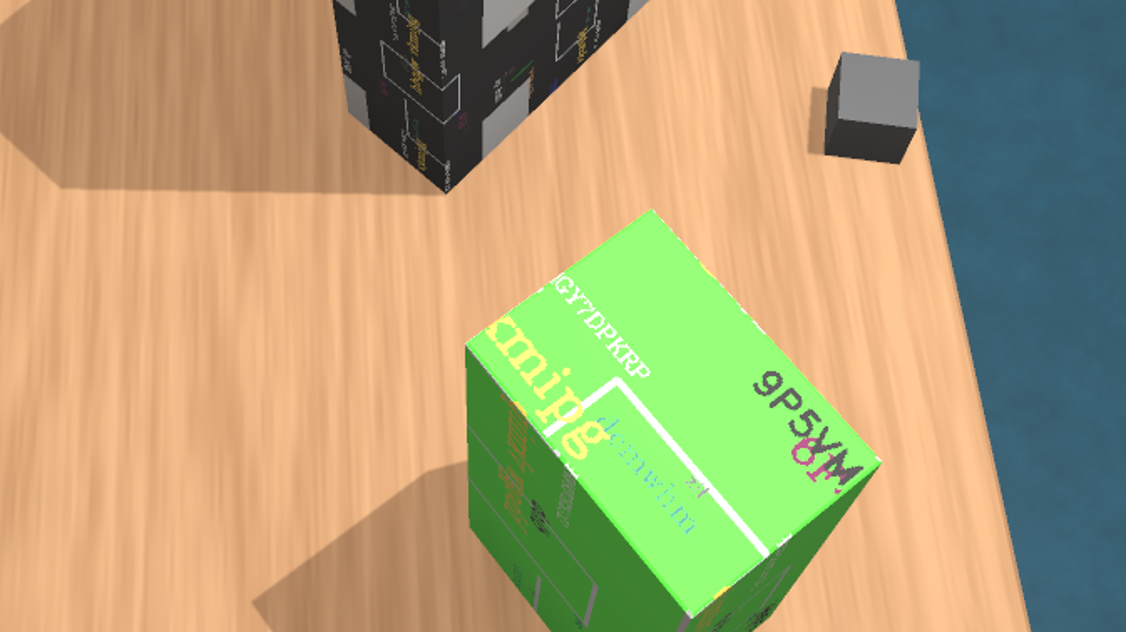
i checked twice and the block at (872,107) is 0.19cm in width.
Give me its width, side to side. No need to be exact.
About 3cm, going by the photo. Is 0.19cm a typo?
